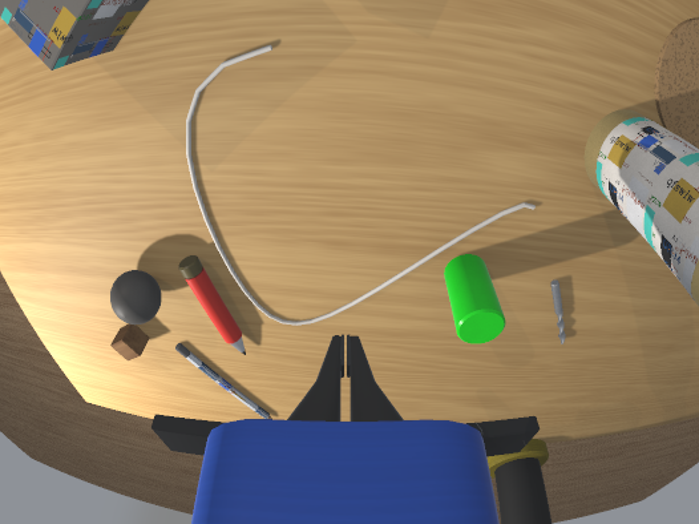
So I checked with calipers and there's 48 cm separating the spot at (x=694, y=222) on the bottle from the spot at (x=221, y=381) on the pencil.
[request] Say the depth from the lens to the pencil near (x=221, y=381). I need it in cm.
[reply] 43 cm from the camera.
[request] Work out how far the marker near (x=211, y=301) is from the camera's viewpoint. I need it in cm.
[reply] The depth is 33 cm.
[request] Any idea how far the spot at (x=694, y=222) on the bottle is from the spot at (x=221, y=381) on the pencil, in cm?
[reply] It's 48 cm.
